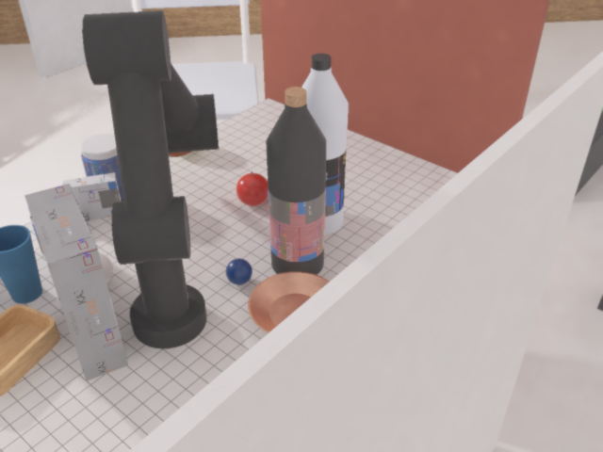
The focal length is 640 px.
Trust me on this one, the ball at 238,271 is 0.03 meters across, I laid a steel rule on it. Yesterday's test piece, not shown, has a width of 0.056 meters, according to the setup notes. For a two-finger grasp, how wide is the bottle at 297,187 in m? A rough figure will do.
0.06 meters.
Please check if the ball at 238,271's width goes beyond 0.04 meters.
No.
